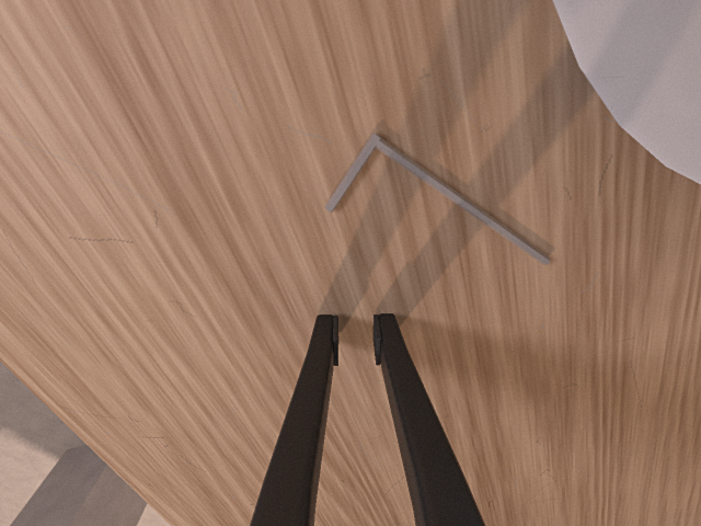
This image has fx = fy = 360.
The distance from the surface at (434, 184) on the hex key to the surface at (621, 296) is 9.8 centimeters.
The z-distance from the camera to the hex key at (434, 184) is 12.5 centimeters.
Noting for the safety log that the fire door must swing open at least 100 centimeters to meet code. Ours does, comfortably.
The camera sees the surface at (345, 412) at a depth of 18.6 centimeters.
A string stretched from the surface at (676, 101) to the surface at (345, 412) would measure 17.7 centimeters.
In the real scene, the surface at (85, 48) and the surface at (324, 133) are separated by 7.6 centimeters, point to point.
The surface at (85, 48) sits 10.8 centimeters from the camera.
